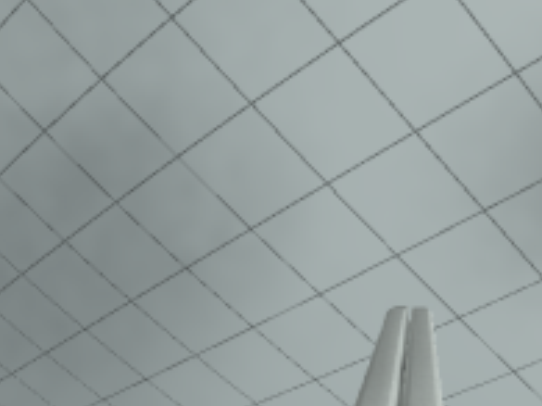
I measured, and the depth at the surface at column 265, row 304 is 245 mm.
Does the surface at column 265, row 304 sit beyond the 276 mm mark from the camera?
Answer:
no
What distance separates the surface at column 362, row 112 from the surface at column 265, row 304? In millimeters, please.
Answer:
~79 mm
